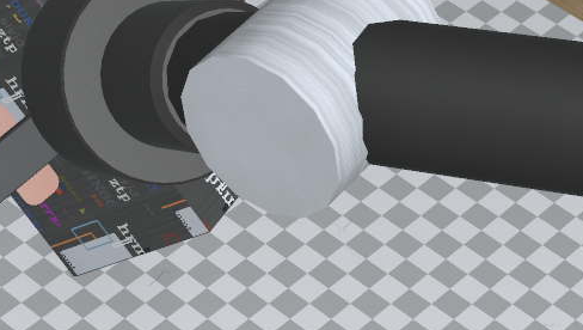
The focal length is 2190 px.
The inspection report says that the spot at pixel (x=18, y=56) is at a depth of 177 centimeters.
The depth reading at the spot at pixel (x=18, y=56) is 177 centimeters.
